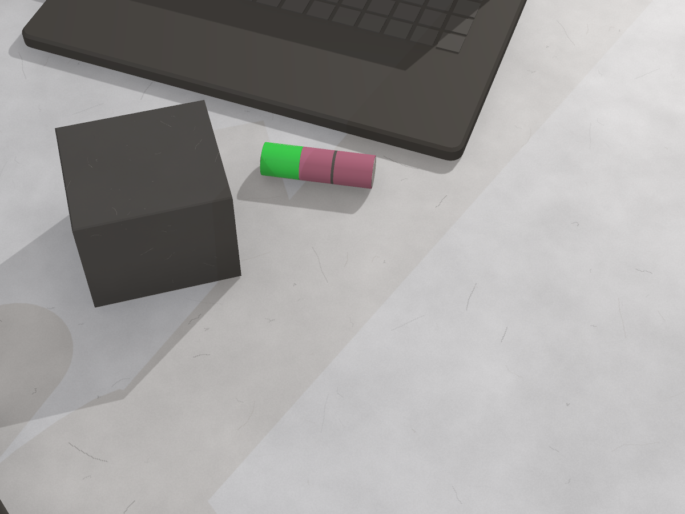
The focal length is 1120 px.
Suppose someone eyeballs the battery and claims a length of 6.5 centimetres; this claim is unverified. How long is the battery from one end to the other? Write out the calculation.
Depth ≈ 68.9 cm
Edge pixels: (260, 158), (374, 172)
Apparent size = √((374 - 260)² + (172 - 158)²) = 115 px
Real size = depth · apparent size / focal length = 68.9 · 115 / 1120 = 7.1 cm
